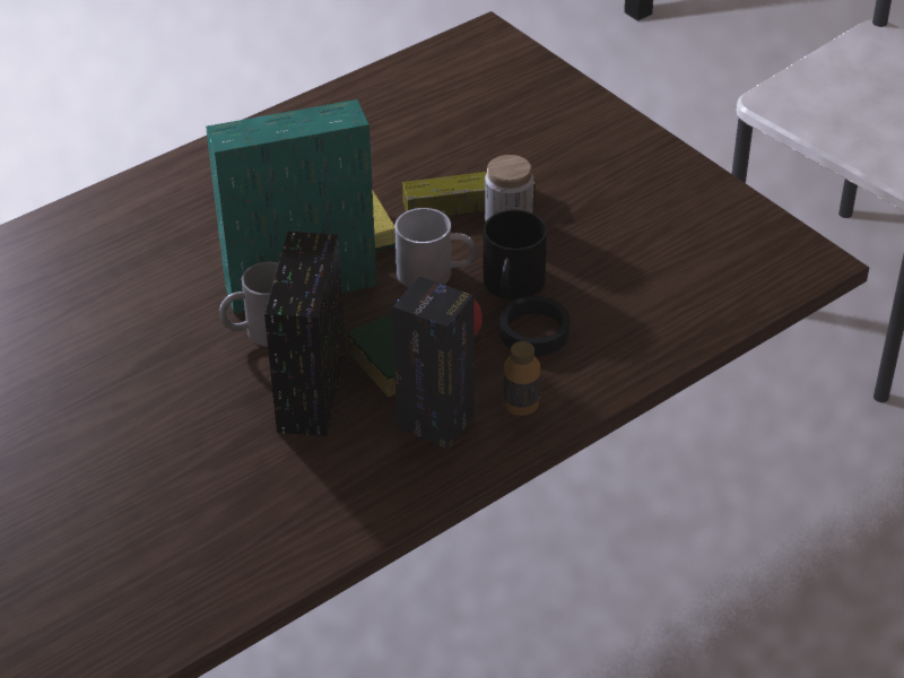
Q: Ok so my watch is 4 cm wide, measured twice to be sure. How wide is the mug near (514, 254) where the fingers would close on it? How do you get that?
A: Depth ≈ 246.8 cm
Edge pixels: (484, 254), (545, 255)
Size in the image = √((545 − 484)² + (255 − 254)²) = 61 px
Focal length ≈ 1800 px
Actual size = depth × size in the image ÷ focal length = 246.8 × 61 ÷ 1800 = 8.4 cm
